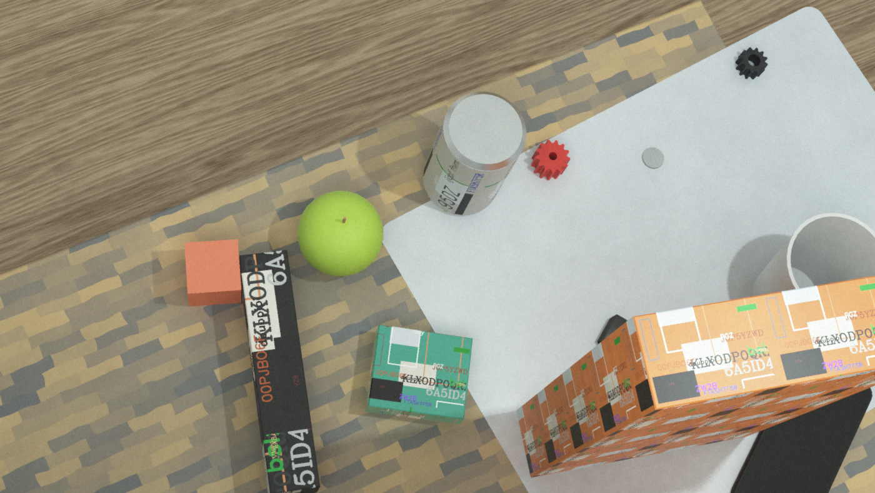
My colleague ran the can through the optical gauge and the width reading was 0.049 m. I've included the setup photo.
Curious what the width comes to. 0.049 m
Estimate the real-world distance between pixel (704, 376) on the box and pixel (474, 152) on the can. 0.244 m
